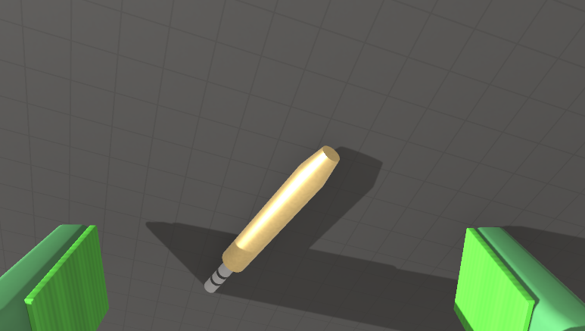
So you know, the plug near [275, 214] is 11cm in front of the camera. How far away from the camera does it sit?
11cm
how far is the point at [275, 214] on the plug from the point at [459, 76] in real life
5.1cm
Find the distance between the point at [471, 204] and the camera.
11.5cm
